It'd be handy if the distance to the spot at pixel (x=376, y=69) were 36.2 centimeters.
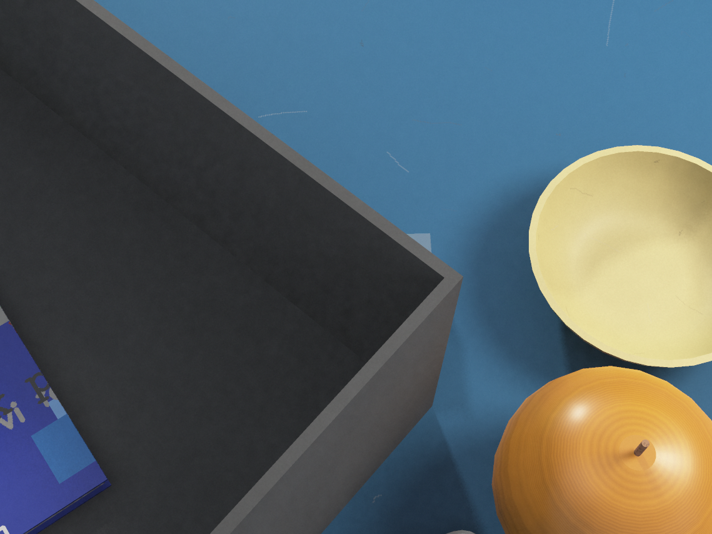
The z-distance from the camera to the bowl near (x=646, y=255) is 46.3 centimeters.
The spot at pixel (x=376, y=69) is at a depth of 51.1 centimeters.
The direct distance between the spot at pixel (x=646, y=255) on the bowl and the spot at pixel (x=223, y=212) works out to 18.3 centimeters.
